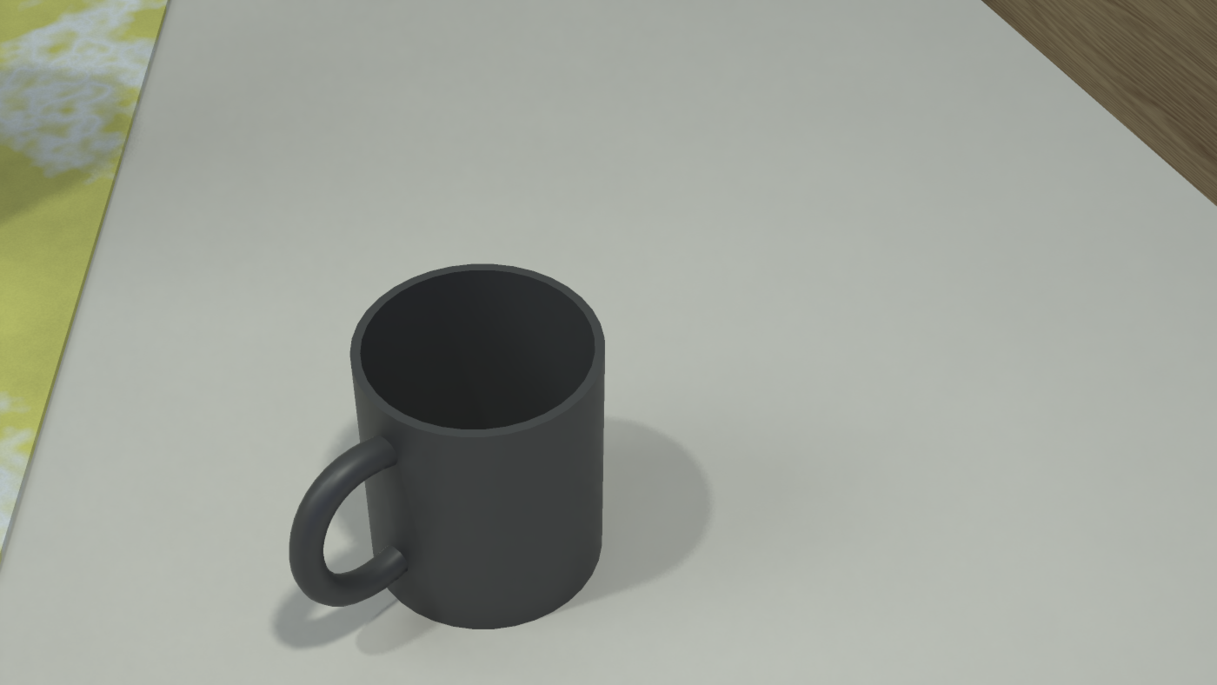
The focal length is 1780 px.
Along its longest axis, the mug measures 11 cm.
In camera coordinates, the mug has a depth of 51 cm.
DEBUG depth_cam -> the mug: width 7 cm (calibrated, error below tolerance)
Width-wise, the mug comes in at 7 cm.
